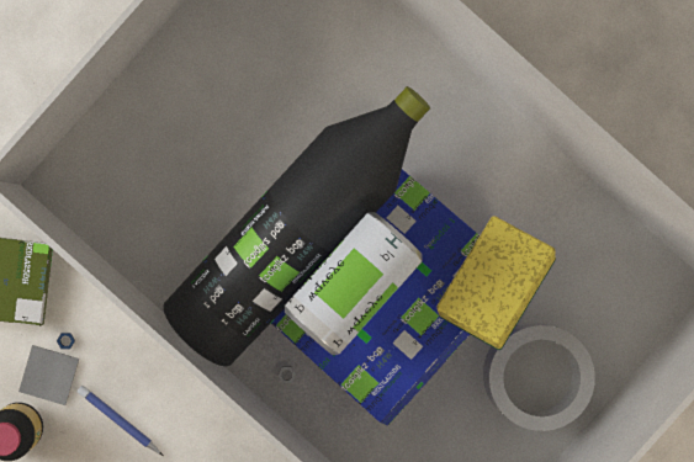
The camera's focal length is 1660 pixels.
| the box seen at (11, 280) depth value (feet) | 5.4 |
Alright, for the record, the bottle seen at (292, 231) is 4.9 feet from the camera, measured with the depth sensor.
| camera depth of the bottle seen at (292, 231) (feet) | 4.9 |
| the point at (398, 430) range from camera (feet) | 5.4 |
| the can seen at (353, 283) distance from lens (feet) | 4.8 |
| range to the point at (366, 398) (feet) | 5.1 |
